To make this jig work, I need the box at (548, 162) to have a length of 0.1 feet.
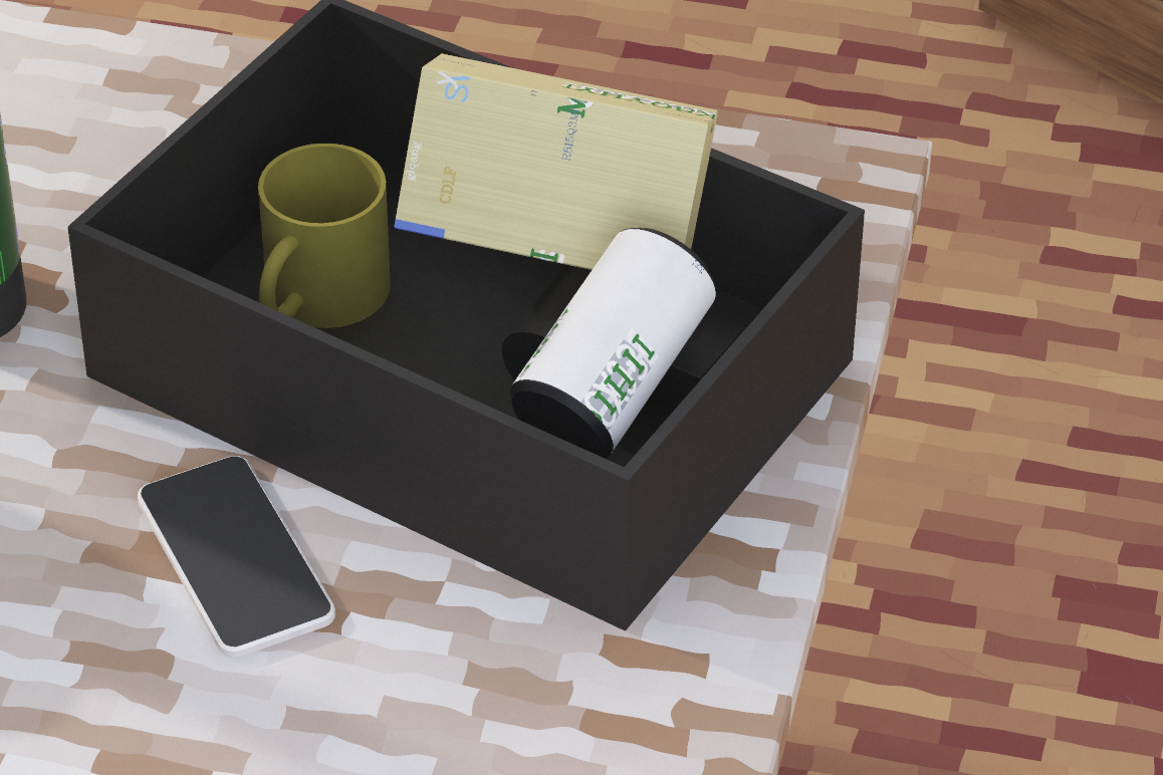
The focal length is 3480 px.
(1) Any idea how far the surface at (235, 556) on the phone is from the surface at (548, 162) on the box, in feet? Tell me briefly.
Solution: ~0.9 feet
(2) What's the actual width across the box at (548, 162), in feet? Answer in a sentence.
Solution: I'd put it at 0.3 feet.
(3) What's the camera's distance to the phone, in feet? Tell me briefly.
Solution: About 6.5 feet.
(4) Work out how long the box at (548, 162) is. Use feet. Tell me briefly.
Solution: Around 0.6 feet long.
